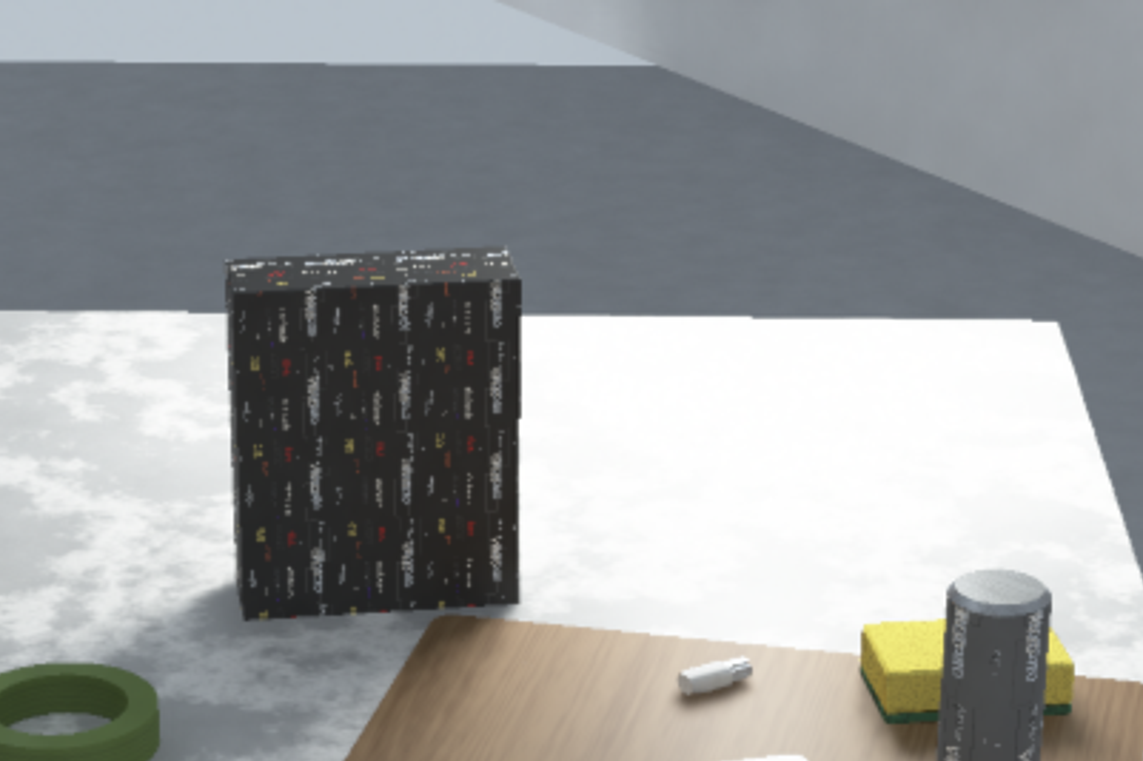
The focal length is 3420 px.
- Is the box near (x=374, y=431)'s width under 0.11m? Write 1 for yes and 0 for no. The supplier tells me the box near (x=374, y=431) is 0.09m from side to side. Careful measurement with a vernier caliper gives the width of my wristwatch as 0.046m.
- 1
